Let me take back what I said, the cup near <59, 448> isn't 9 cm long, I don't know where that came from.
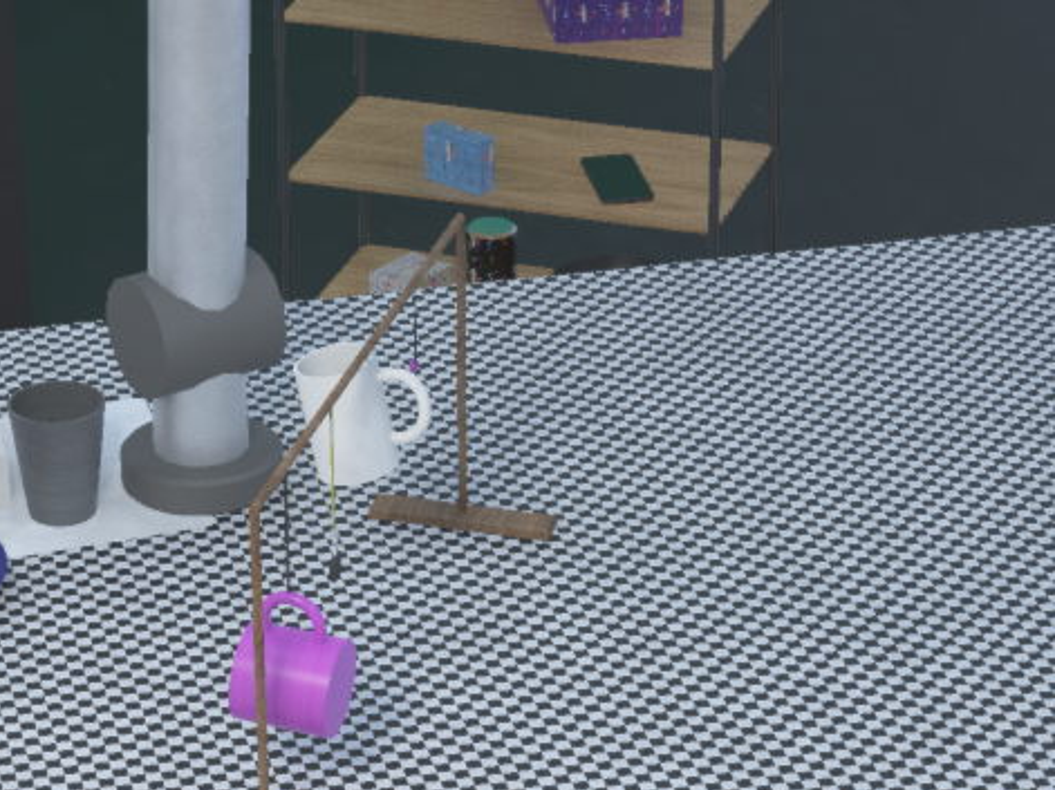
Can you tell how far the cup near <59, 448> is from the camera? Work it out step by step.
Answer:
True size ≈ 12.6 cm
Endpoints: (55, 381), (55, 524)
Size in pixels = 524 - 381 = 143 px
Focal length ≈ 3980 px
Depth = focal length * true size / size in pixels = 3980 * 12.6 / 143 = 350.7 cm
